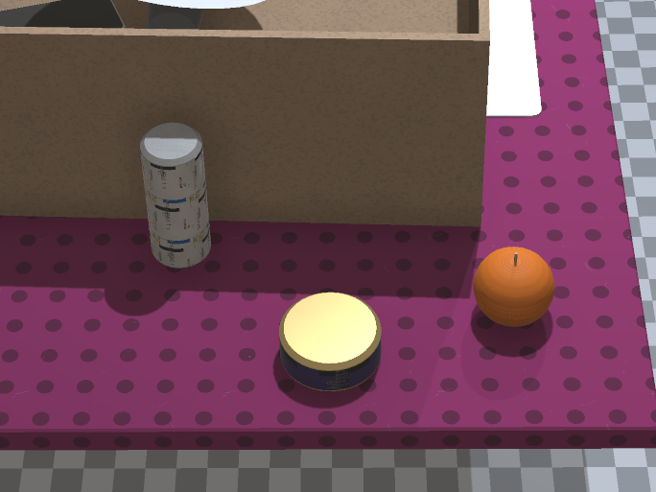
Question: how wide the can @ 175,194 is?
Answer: 0.05 meters

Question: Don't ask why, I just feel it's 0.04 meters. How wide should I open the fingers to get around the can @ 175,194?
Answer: 0.05 meters

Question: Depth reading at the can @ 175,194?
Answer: 1.67 meters

